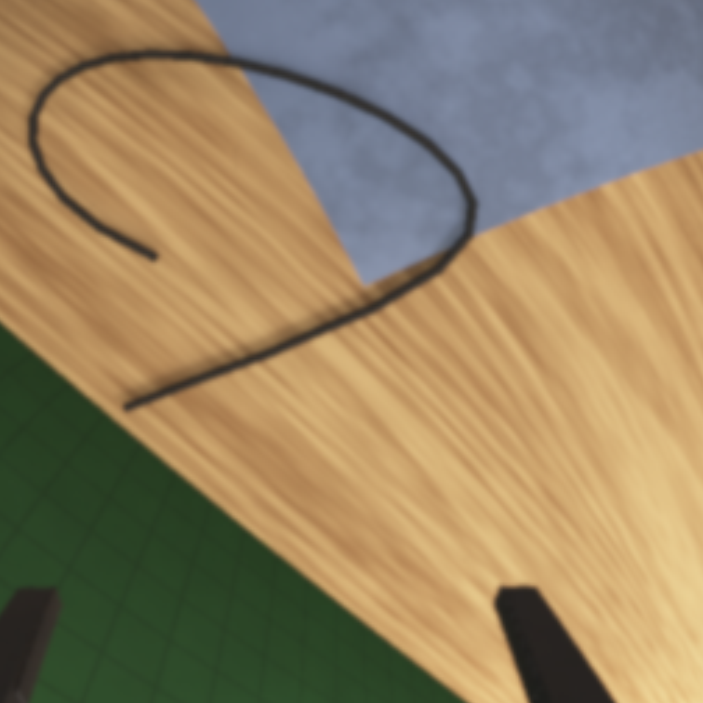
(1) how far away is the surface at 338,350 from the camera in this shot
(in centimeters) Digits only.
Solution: 19.5
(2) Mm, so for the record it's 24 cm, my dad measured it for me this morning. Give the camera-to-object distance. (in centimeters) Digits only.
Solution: 24
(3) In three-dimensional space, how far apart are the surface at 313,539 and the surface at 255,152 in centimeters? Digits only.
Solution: 18.3
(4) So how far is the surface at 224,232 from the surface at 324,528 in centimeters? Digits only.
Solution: 14.8
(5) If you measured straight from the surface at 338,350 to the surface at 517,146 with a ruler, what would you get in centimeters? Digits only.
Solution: 11.4
